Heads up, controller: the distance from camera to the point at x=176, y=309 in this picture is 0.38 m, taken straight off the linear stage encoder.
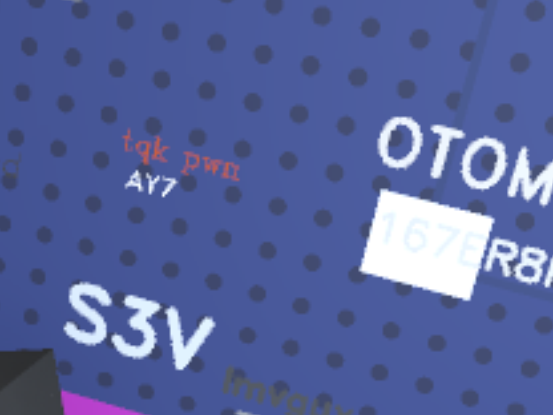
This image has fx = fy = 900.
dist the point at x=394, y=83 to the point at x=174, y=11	0.09 m
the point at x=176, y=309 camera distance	0.38 m
